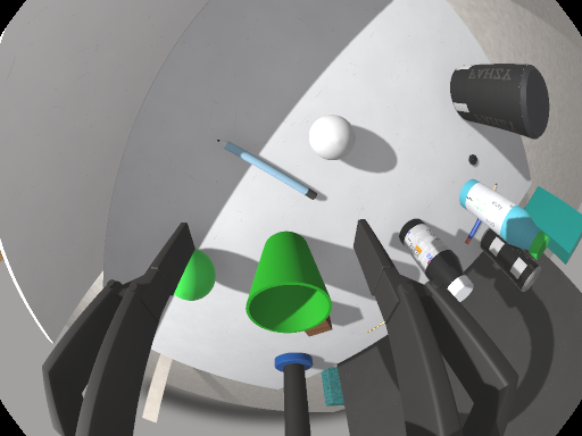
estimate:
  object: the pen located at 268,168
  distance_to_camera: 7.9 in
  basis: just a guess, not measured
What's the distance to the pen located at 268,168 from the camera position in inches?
8.2 in
